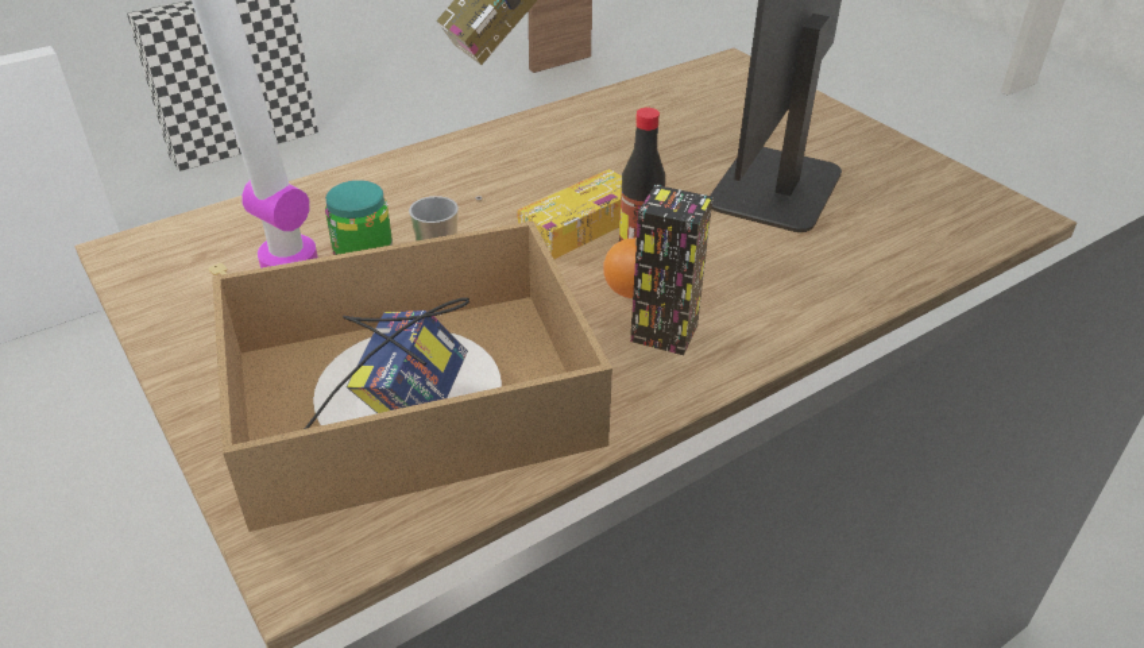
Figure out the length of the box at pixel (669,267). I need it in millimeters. 210
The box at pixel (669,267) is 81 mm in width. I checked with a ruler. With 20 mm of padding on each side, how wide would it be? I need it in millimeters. 121
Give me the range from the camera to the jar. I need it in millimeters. 1221
